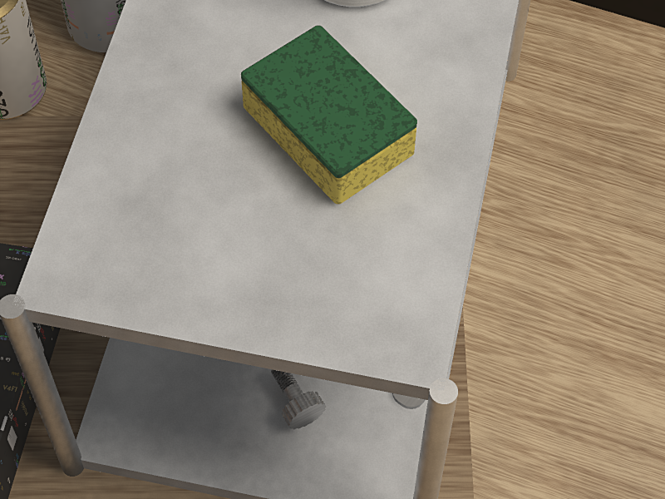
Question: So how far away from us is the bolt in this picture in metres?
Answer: About 0.961 m

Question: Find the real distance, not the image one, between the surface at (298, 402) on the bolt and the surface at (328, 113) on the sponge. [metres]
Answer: About 0.234 m

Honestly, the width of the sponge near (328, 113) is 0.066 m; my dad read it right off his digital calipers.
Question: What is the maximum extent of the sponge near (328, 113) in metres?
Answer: About 0.098 m

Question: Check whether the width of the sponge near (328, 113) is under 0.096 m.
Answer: Yes

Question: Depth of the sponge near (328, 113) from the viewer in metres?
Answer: About 0.816 m

